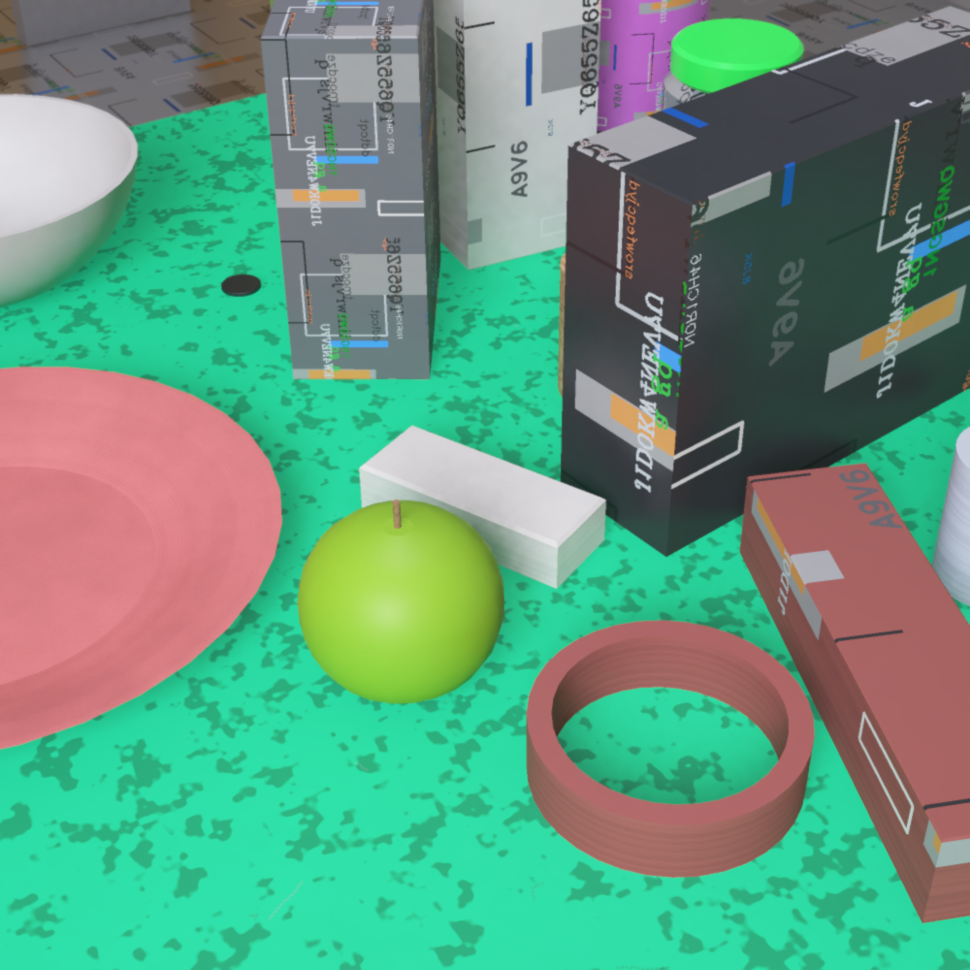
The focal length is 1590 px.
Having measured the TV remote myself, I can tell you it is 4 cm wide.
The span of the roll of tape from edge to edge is 9 cm.
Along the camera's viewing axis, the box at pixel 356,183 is 66 cm out.
